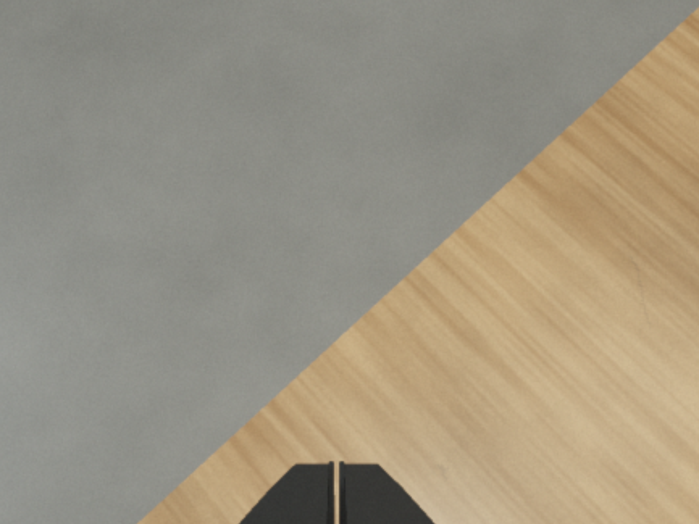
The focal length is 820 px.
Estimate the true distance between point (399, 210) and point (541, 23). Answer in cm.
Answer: 7.7 cm
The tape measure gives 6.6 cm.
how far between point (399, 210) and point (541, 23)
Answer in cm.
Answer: 6.6 cm
